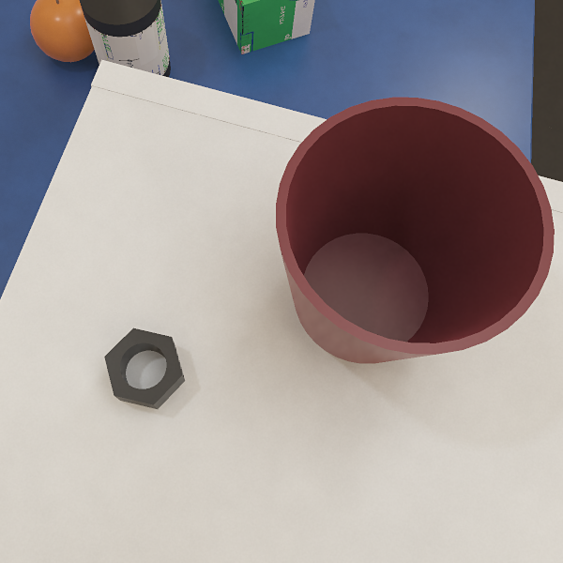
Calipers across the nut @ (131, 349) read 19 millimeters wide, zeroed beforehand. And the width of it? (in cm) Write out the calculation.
True size ≈ 1.9 cm (as stated)
No estimate is needed, so the answer is 1.9 cm.
